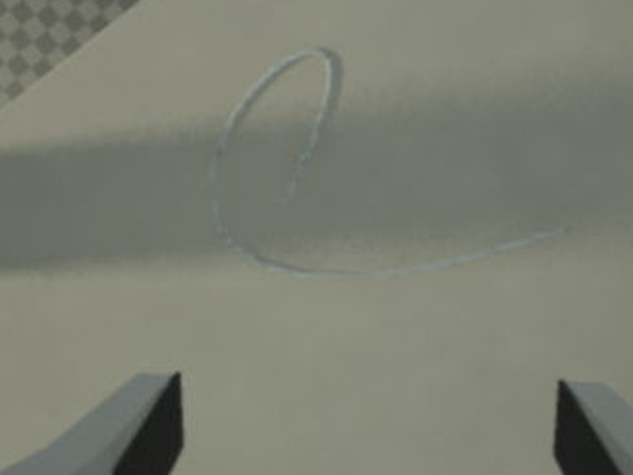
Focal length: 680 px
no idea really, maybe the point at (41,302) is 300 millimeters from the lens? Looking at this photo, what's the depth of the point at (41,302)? 441 millimeters
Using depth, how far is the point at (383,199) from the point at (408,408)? 137 millimeters
